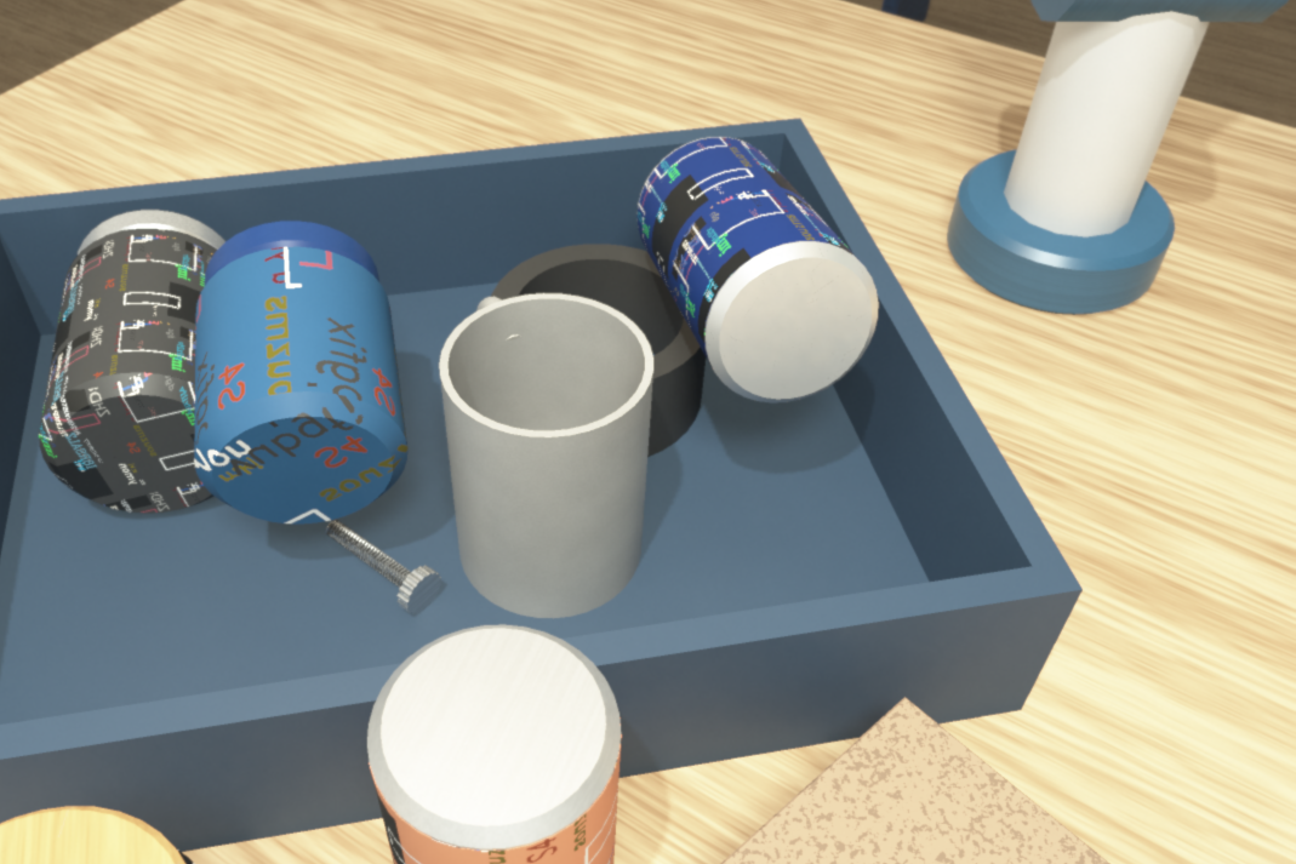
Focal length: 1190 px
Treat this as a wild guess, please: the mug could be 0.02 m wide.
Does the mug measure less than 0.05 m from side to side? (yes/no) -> no
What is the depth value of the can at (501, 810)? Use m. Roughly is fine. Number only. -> 0.29
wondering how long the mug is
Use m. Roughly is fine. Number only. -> 0.13
